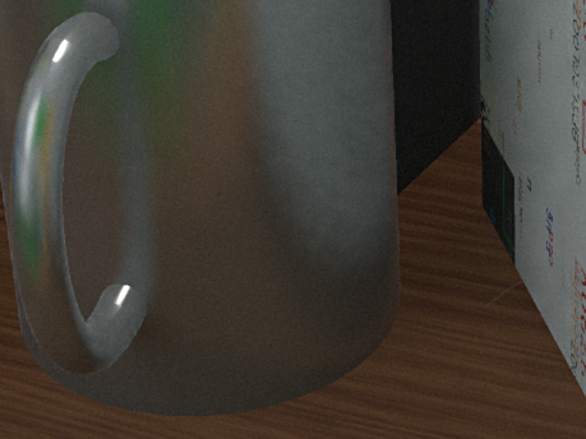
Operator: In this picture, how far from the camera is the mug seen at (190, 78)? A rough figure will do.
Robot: About 0.5 metres.
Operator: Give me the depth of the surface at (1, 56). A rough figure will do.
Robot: About 0.52 metres.
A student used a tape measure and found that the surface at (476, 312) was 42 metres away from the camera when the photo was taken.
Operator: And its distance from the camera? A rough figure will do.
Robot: 42 metres can't be right. It looks like about 0.57 metres.
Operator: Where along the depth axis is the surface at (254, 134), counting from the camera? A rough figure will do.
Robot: About 0.51 metres.
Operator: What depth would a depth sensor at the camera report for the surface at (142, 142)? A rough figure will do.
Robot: About 0.51 metres.
